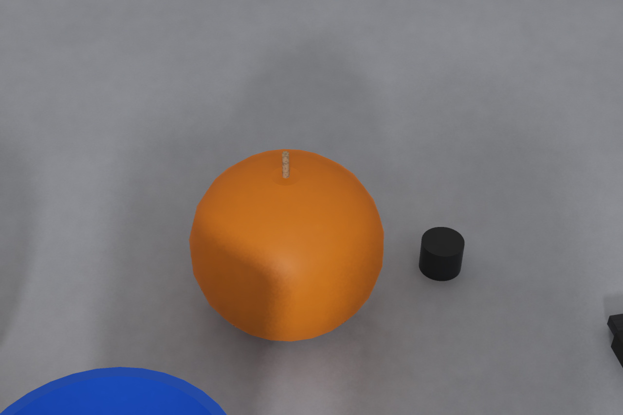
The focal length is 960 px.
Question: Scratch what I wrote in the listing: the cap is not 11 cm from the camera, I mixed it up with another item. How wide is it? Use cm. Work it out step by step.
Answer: Depth ≈ 38.7 cm
Edge pixels: (420, 251), (462, 256)
Span in the image = √((462 - 420)² + (256 - 251)²) = 42 px
Real span = depth · span in the image / focal length = 38.7 · 42 / 960 = 1.7 cm
